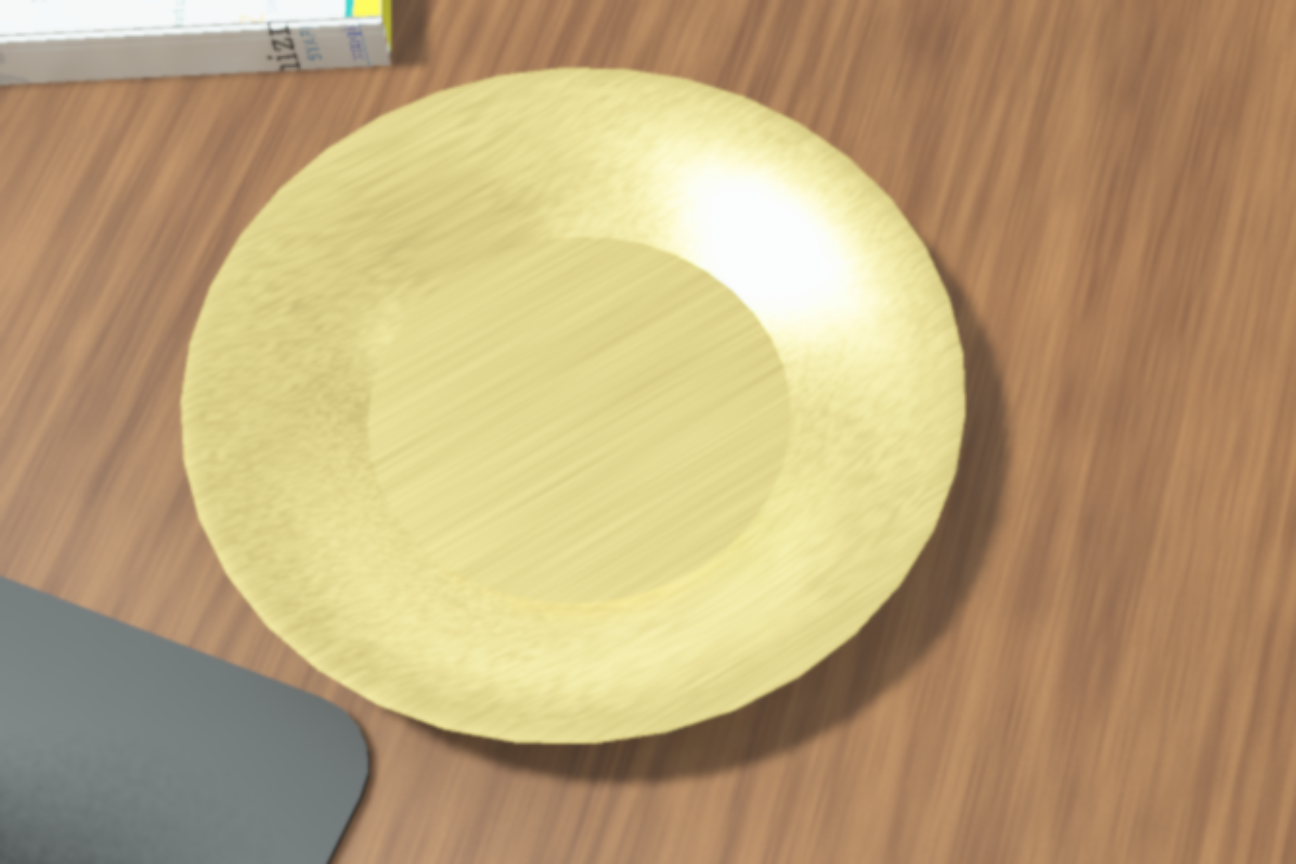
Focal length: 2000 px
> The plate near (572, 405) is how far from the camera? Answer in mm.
378 mm.
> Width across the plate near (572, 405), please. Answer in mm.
142 mm.
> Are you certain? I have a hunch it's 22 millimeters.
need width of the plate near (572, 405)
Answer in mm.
142 mm.
